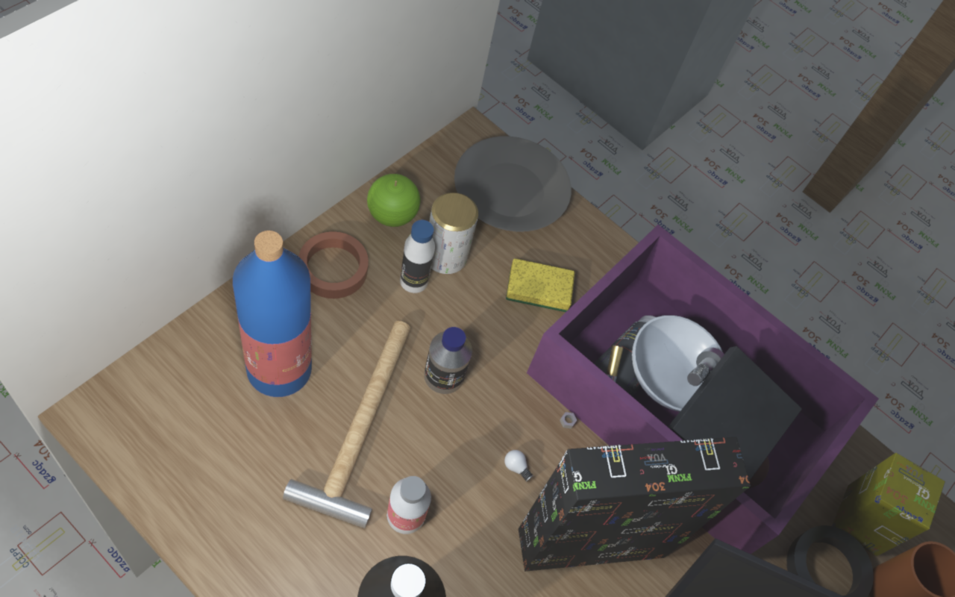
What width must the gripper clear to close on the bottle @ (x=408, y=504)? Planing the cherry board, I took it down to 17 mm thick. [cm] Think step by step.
Depth ≈ 112.4 cm
Endpoints: (390, 500), (427, 509)
Apparent span = √((427 - 390)² + (509 - 500)²) = 38 px
Focal length ≈ 930 px
Real span = depth · apparent span / focal length = 112.4 · 38 / 930 = 4.6 cm
